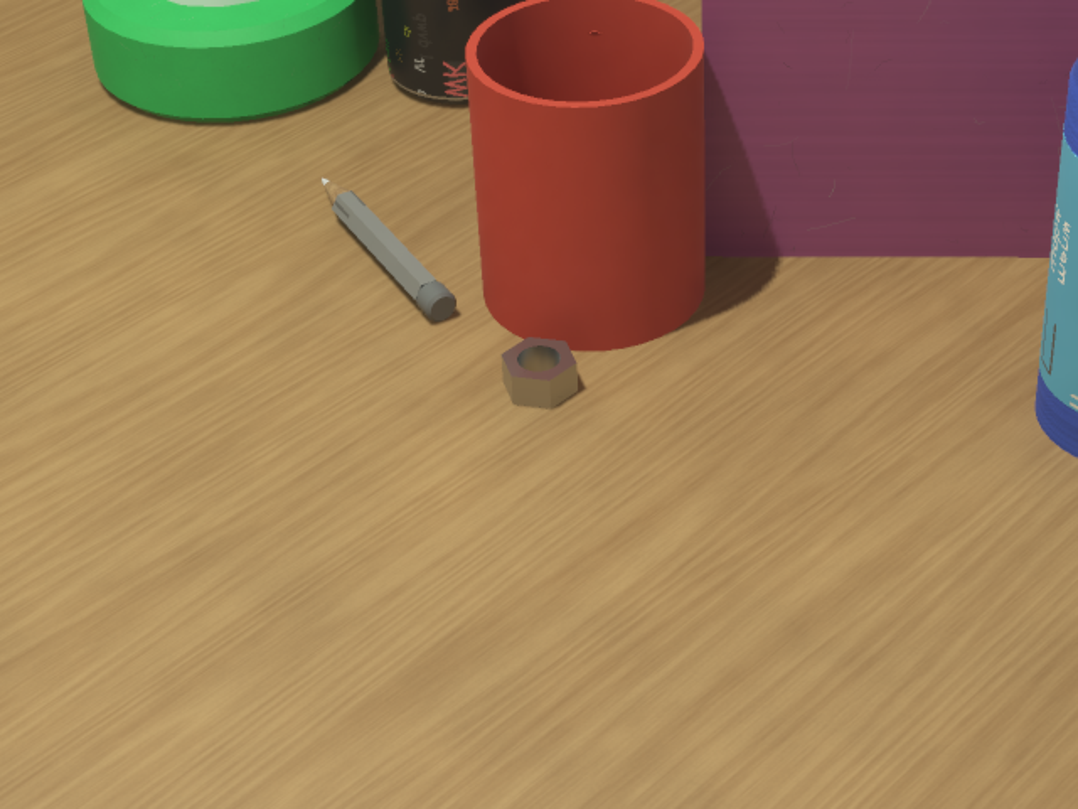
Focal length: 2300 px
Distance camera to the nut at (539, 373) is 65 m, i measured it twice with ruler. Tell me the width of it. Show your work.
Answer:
65 m can't be right, so I'll go by the picture.
Depth ≈ 65.1 cm
Opposite edges: (502, 373), (576, 373)
Apparent span = 576 − 502 = 74 px
Actual span = depth × apparent span / focal length = 65.1 × 74 / 2300 = 2.1 cm
